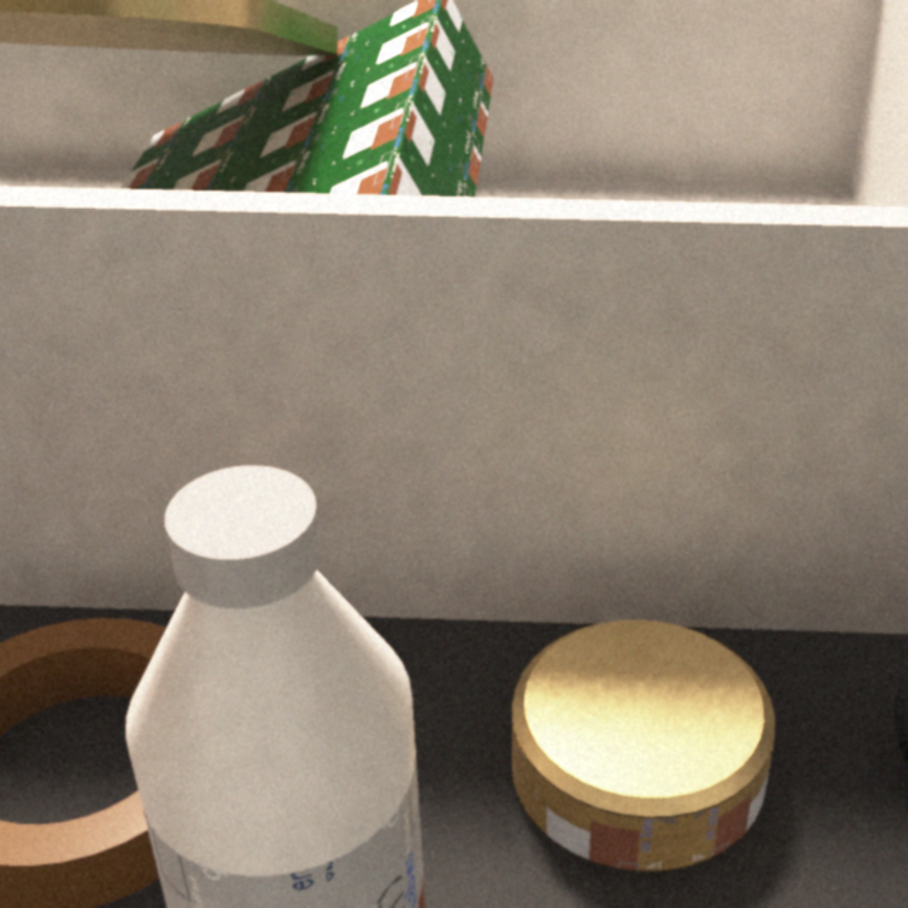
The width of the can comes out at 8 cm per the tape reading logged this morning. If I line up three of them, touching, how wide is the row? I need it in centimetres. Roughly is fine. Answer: It works out to 24 cm.
